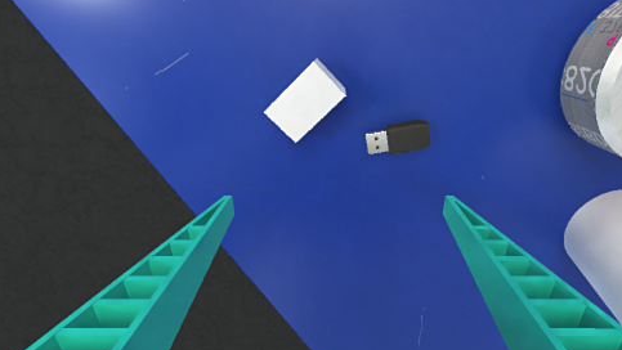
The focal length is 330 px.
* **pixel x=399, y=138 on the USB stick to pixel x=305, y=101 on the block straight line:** 57mm
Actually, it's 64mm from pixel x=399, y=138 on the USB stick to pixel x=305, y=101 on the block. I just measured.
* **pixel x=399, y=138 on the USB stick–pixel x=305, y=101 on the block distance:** 64mm
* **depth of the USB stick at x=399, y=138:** 200mm
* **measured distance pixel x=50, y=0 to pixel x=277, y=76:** 135mm
